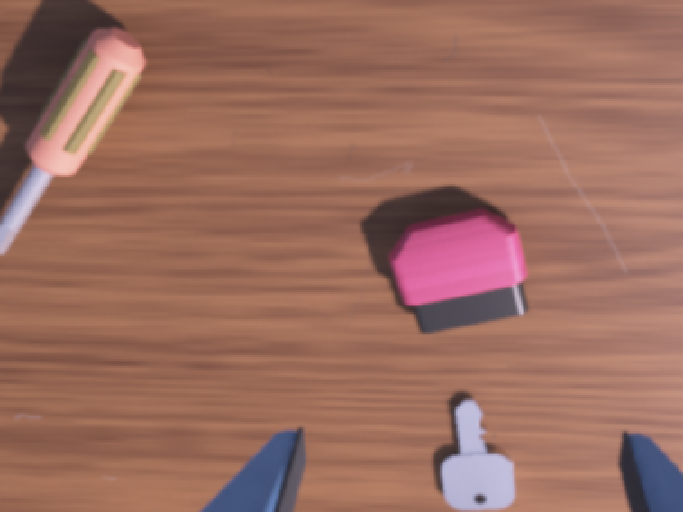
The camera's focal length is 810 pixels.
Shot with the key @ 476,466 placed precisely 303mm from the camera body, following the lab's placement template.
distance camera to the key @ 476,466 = 303mm
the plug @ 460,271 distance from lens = 261mm
